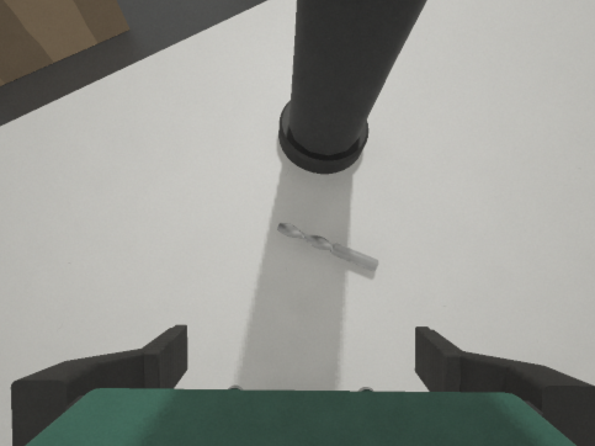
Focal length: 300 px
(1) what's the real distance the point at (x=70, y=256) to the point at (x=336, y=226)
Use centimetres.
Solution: 23.2
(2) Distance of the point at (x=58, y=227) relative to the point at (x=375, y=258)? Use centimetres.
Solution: 28
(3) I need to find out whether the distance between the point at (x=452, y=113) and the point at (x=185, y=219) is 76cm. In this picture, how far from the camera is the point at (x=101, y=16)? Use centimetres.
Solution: 123.2
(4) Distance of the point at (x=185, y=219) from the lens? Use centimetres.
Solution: 27
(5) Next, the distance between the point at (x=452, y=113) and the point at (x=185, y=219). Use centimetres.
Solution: 30.8
